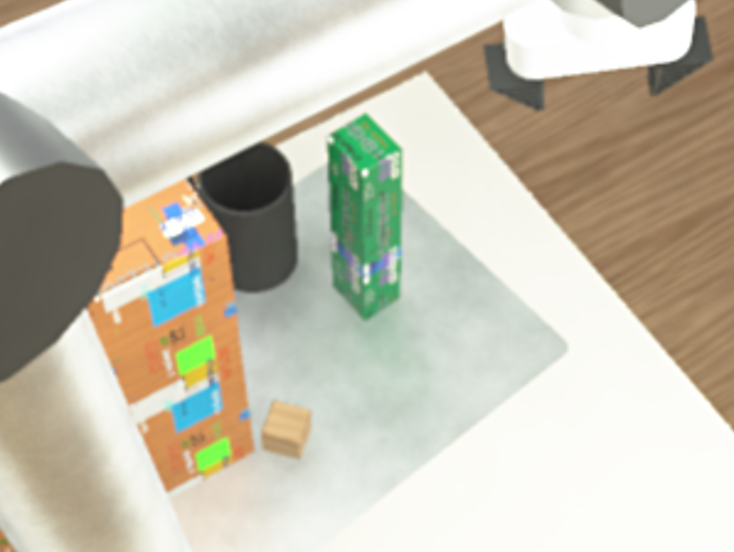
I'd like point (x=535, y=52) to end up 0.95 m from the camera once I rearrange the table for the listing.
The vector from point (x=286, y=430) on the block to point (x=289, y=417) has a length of 0.011 m.
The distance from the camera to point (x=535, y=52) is 0.945 m.
